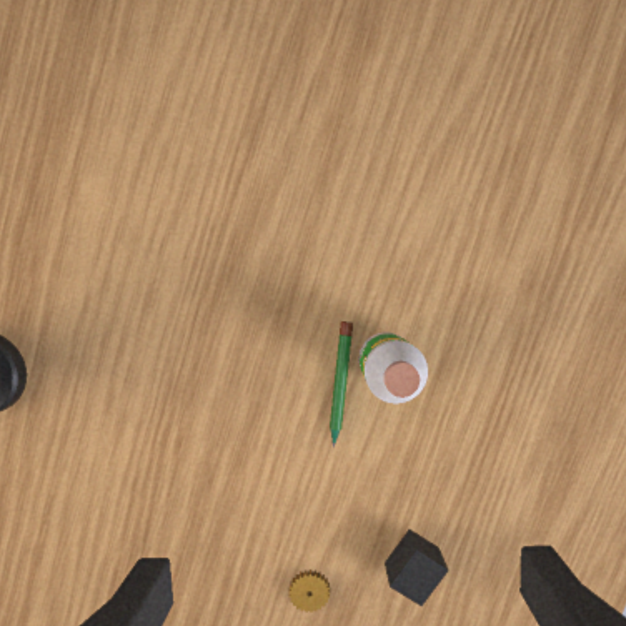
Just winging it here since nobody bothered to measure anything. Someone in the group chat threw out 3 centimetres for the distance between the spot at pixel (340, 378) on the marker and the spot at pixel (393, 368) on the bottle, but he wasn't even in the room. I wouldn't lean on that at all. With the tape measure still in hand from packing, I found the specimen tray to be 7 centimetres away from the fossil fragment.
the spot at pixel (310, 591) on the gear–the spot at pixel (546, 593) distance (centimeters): 52
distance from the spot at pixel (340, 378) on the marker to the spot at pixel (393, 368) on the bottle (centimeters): 12
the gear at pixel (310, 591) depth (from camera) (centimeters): 56
